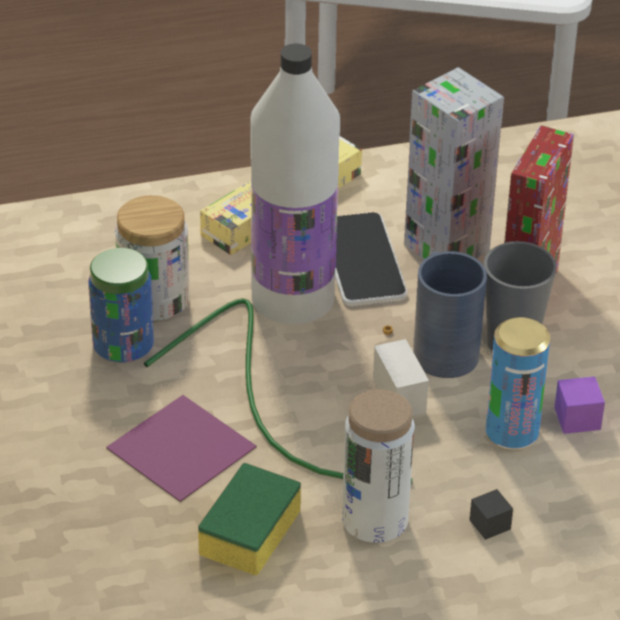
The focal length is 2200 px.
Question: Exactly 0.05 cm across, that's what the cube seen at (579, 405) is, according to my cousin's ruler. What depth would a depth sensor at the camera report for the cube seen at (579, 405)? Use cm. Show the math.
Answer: 0.05 cm can't be right, so I'll go by the picture.
Actual span ~ 5.0 cm
Edges: (554, 407), (604, 402)
Apparent span = sqrt((604 - 554)**2 + (407 - 402)**2) = 50 px
Depth = focal length * actual span / apparent span = 2200 * 5.0 / 50 = 220.0 cm
